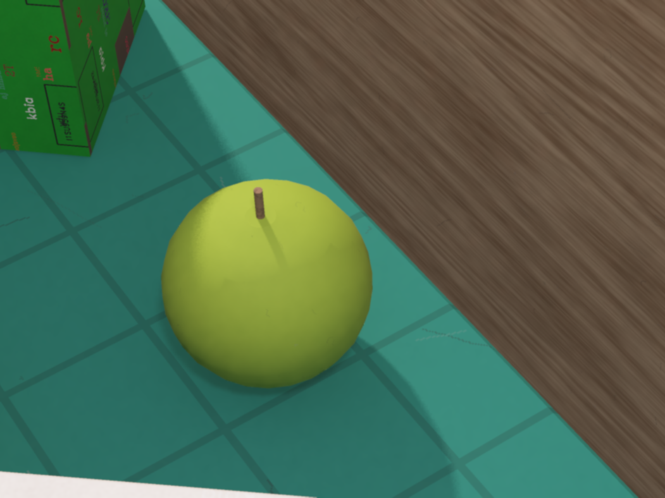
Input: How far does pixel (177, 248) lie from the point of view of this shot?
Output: 456 millimeters.
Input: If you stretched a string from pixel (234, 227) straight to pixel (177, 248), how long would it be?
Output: 19 millimeters.
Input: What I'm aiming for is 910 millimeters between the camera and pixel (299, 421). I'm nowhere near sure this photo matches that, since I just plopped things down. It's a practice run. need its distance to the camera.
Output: 472 millimeters.
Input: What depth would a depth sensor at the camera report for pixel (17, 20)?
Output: 507 millimeters.
